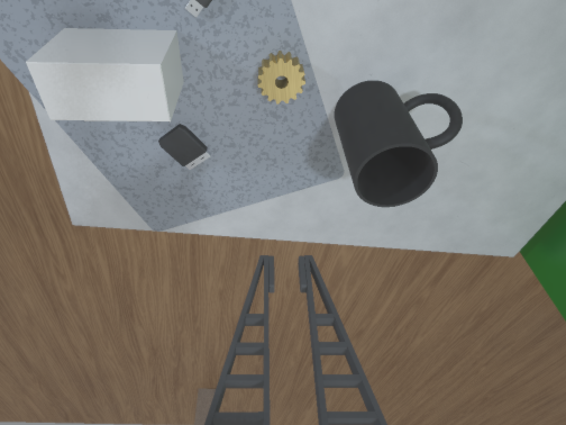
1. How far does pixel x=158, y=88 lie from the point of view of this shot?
11.1 inches
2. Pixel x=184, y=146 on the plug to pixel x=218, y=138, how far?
1.5 inches
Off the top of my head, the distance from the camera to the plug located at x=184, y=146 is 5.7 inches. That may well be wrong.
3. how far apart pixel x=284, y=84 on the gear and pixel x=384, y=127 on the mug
4.3 inches
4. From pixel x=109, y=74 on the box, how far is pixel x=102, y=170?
7.3 inches
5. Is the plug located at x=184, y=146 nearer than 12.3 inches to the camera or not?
No
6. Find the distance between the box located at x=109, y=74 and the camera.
10.7 inches
